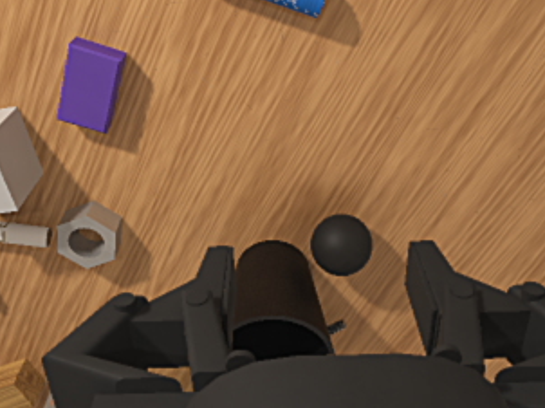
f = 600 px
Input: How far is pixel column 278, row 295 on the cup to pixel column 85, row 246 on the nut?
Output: 150 mm
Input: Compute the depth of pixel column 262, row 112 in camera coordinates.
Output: Somewhere near 387 mm.
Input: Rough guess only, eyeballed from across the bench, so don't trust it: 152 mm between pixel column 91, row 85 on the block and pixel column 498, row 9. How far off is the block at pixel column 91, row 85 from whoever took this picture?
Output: 360 mm from the camera.
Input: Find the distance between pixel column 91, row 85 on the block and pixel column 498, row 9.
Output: It comes to 246 mm.
